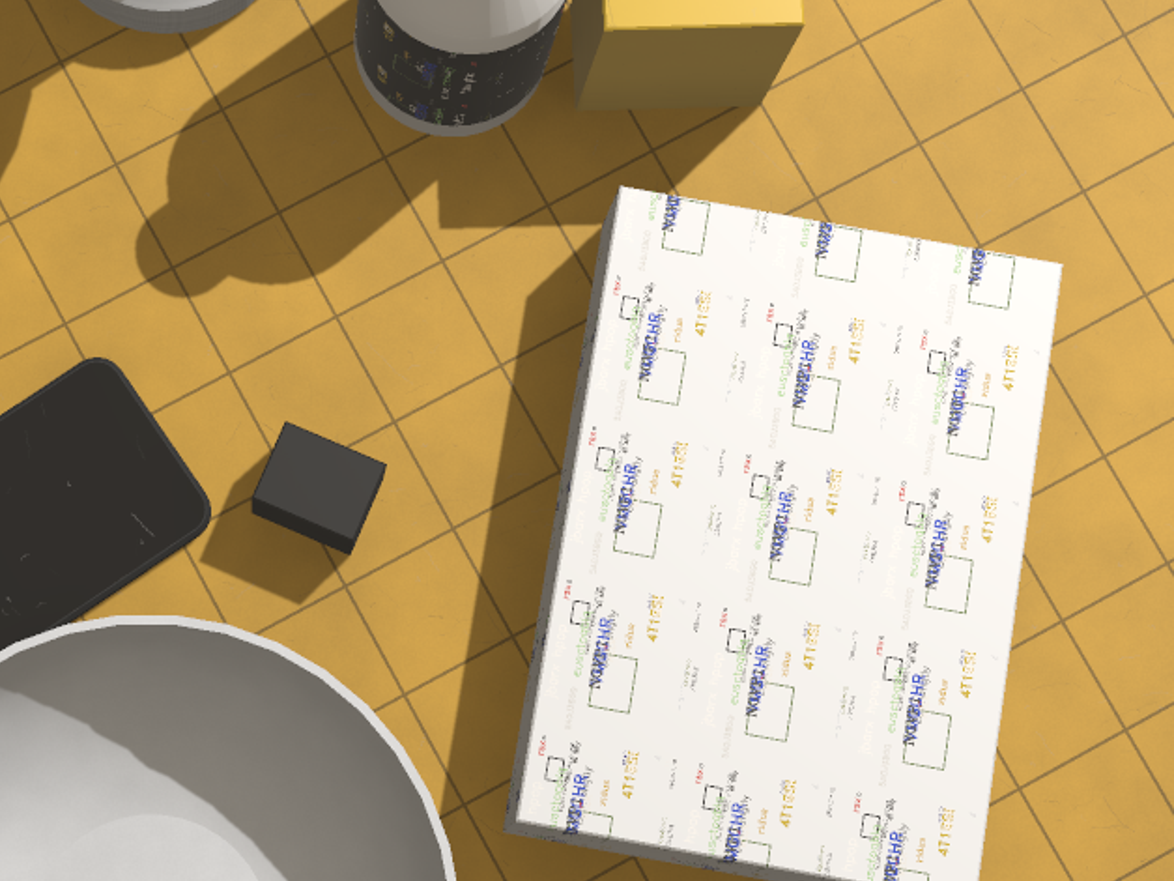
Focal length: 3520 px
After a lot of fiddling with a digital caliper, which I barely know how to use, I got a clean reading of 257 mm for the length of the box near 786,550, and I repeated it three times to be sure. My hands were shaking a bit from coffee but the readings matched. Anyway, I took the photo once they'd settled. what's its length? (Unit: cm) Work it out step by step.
Actual size = 25.7 cm (as stated)
Answer: 25.7 cm
